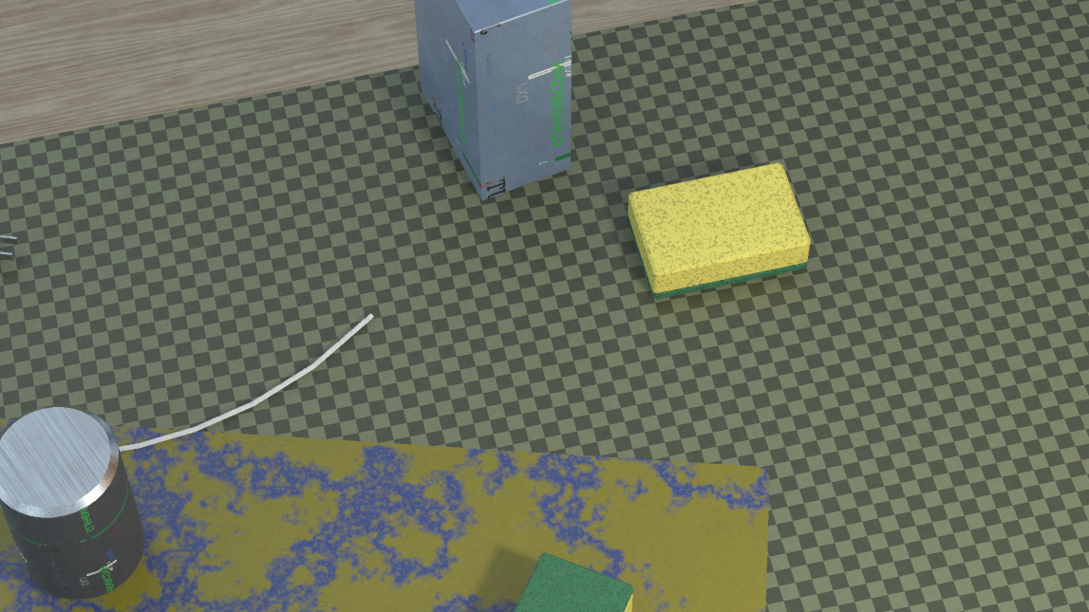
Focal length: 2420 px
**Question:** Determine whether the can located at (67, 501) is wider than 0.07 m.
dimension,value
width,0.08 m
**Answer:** Yes.

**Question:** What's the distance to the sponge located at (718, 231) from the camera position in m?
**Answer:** 1.71 m.

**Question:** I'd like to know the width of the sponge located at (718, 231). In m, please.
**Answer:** 0.08 m.

